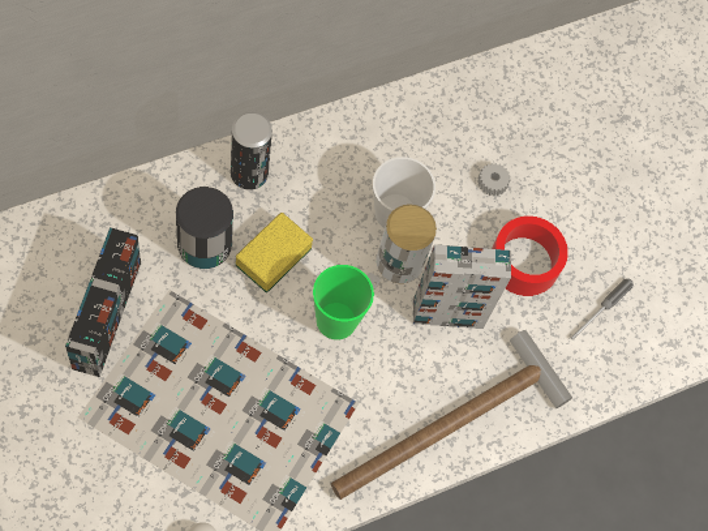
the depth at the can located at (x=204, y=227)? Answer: About 1.71m
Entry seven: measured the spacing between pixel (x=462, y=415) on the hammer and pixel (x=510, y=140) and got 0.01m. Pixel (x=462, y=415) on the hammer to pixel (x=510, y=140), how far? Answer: I think there's been a mix-up: it looks like 0.43m, not 0.01m.
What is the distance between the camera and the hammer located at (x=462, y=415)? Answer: About 1.73m
